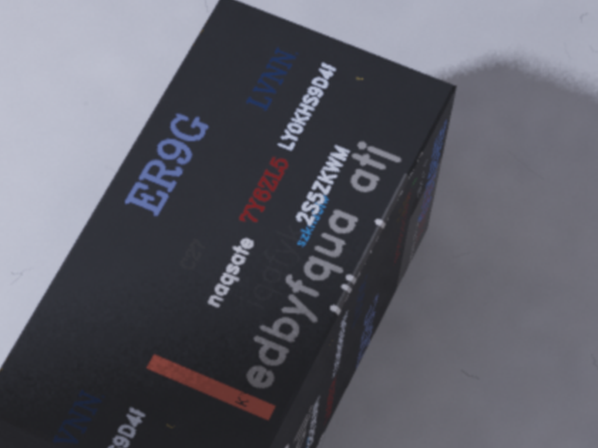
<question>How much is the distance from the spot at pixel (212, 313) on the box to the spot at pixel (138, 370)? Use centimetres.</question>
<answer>My estimate is 2.2 cm.</answer>
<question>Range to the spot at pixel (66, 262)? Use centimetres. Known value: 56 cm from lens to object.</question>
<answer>The depth is 56 cm.</answer>
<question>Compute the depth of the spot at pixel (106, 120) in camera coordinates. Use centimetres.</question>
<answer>The depth is 66.3 cm.</answer>
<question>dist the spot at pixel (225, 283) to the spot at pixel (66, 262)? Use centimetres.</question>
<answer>3.7 cm</answer>
